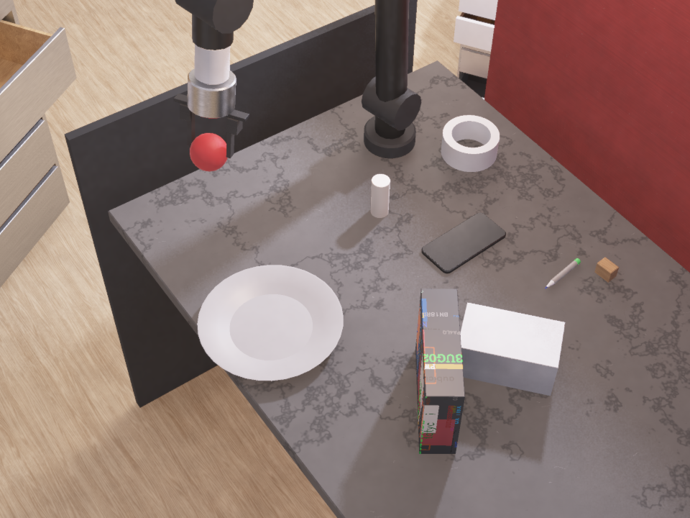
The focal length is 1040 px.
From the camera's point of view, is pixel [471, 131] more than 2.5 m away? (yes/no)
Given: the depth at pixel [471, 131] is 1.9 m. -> no
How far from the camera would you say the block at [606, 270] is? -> Depth: 1.68 m.
